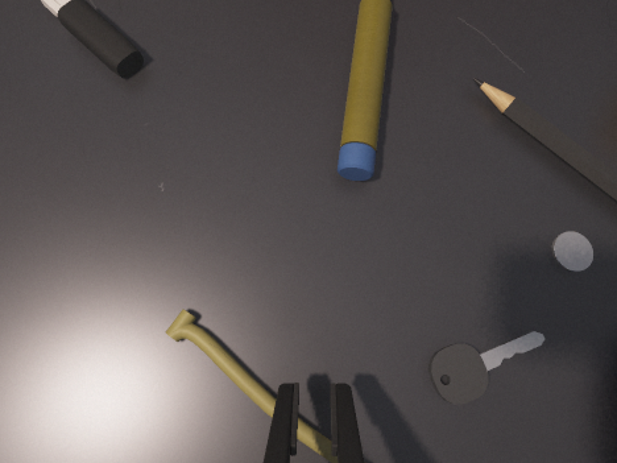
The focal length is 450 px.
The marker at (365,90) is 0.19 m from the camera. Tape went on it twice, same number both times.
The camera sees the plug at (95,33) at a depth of 0.194 m.
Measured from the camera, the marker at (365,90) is 0.19 m away.
